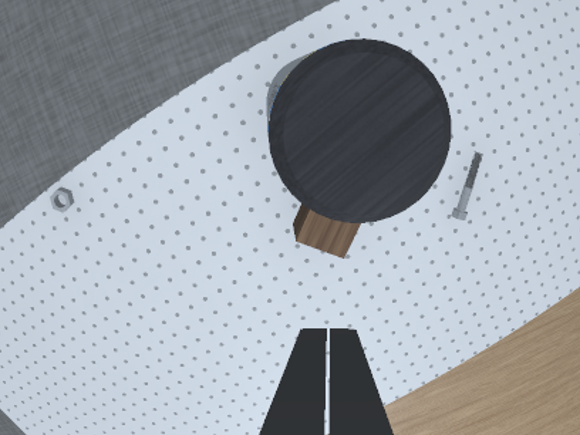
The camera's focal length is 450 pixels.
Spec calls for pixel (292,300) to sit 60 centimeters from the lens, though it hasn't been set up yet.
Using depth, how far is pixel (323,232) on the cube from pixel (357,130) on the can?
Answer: approximately 12.5 centimeters
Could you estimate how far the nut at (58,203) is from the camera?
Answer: approximately 25.1 centimeters
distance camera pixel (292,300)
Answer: approximately 28.4 centimeters
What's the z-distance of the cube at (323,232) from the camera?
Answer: approximately 23.9 centimeters
